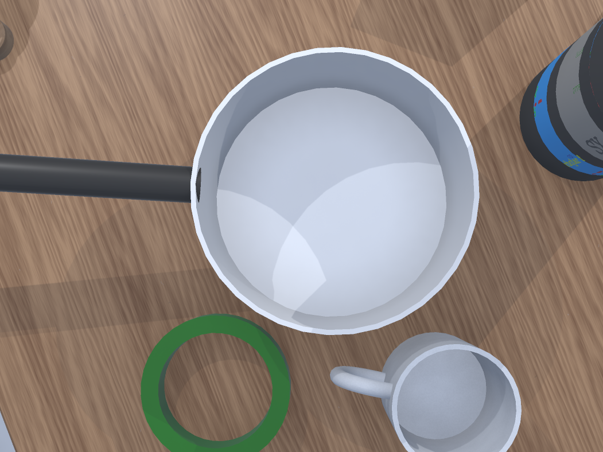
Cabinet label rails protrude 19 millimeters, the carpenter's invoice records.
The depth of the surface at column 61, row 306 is 611 millimeters.
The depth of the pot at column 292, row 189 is 609 millimeters.
